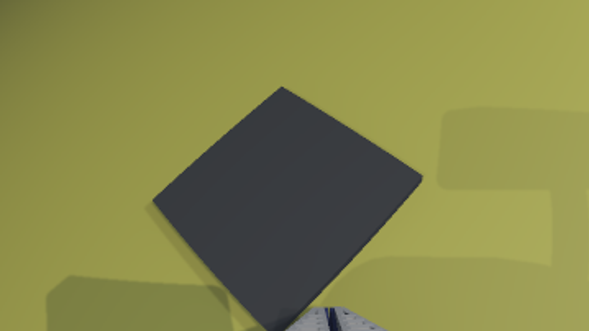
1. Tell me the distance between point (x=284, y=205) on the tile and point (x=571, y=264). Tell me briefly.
Somewhere around 0.123 m.
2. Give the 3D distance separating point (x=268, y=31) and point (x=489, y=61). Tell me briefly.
It comes to 0.136 m.
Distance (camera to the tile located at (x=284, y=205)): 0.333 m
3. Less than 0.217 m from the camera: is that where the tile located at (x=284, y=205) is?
nope
